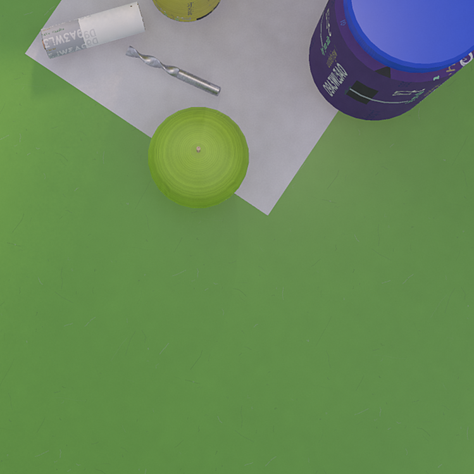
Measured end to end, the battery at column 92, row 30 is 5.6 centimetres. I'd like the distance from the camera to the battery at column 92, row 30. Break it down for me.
True size ≈ 5.6 cm (given)
Opposite edges: (43, 44), (141, 16)
Apparent size = √((141 − 43)² + (44 − 16)²) = 102 px
Focal length ≈ 900 px
Distance = focal length × true size ÷ apparent size = 900 × 5.6 ÷ 102 = 49.4 cm
